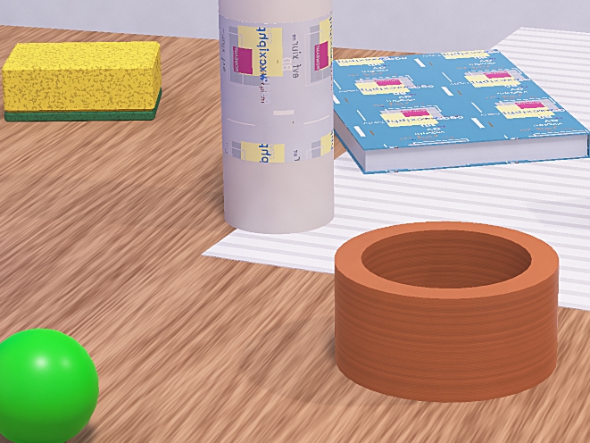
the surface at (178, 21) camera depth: 1796 mm
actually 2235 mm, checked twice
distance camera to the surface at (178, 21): 2235 mm
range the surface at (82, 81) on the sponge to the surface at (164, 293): 388 mm
